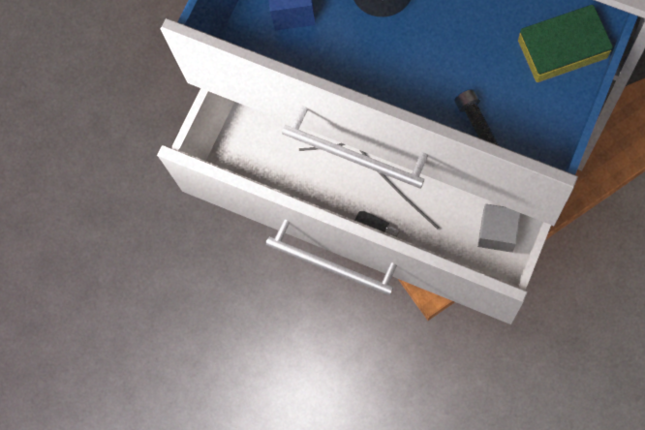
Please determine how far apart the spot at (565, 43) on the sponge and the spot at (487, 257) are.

27 cm

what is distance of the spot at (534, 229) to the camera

121.1 cm

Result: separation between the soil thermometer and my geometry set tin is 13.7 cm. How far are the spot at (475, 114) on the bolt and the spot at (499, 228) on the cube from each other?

15.6 cm

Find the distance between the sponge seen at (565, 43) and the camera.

109 cm

